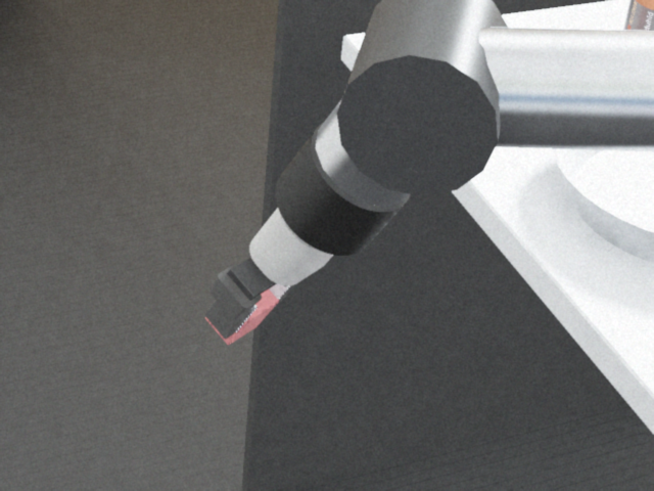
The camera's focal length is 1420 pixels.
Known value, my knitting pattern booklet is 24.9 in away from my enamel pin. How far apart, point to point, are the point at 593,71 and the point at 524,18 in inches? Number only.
30.8
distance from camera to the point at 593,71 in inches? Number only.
29
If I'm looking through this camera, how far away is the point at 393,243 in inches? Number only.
71.9
